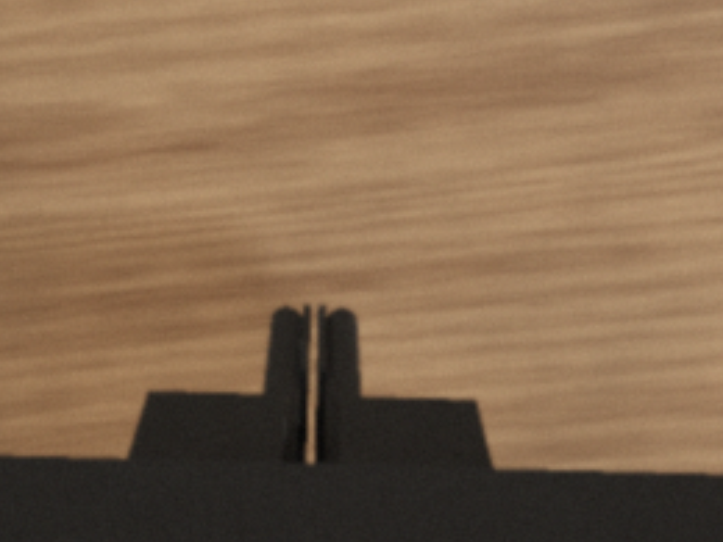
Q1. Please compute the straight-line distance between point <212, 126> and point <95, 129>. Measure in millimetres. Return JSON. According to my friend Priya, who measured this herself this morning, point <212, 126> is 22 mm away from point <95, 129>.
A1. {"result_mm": 22}

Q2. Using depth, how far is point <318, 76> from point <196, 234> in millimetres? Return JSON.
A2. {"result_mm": 39}

